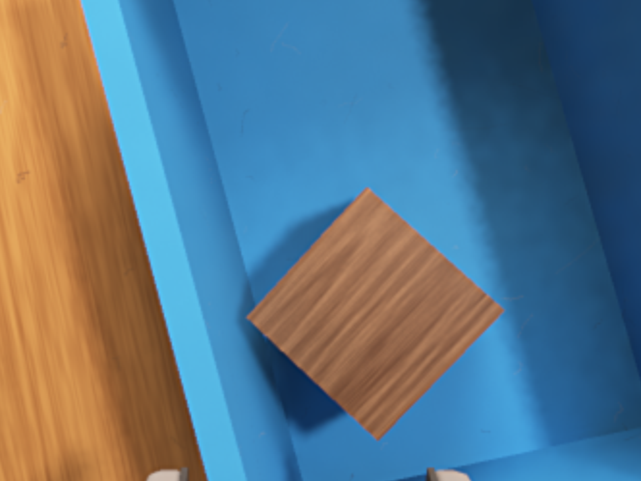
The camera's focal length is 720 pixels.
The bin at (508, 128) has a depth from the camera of 21.3 cm.
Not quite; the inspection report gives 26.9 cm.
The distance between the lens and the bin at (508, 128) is 26.9 cm.
